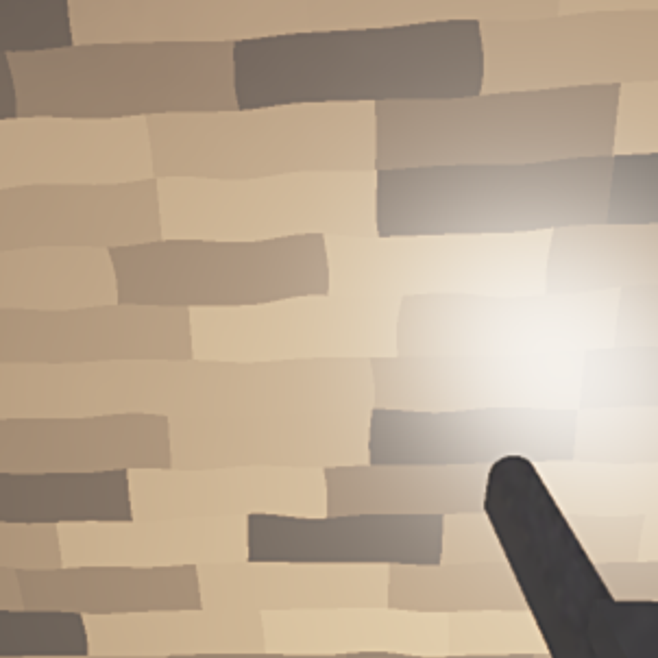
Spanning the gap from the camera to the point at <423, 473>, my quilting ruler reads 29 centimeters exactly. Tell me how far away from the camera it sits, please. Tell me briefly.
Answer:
That's 29 centimeters.
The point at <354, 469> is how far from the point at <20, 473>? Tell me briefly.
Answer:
Straight line: 12.6 centimeters.
